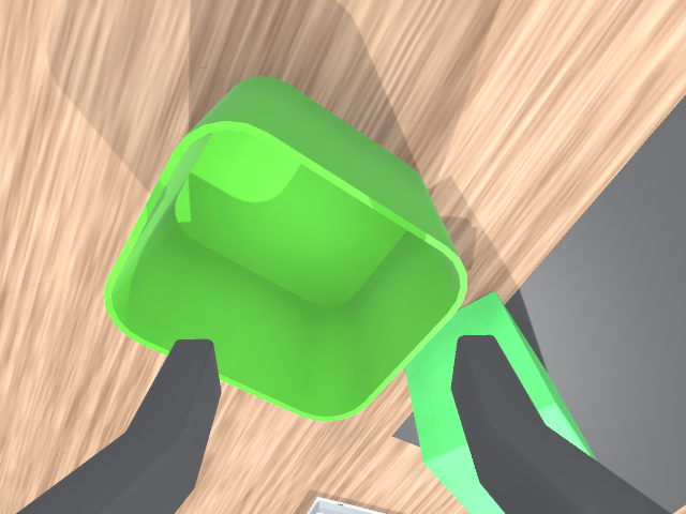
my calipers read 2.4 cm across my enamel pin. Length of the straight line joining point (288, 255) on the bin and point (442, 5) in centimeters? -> 11.6
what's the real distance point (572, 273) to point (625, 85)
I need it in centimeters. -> 8.5
